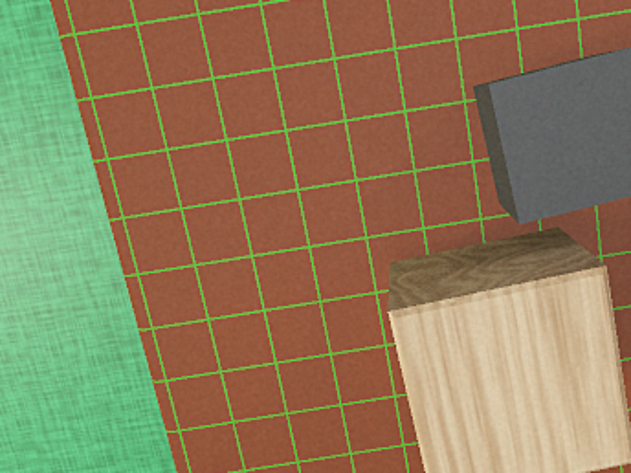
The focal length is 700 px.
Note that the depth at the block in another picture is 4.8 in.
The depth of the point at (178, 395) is 8.6 in.
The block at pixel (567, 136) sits 6.2 in from the camera.
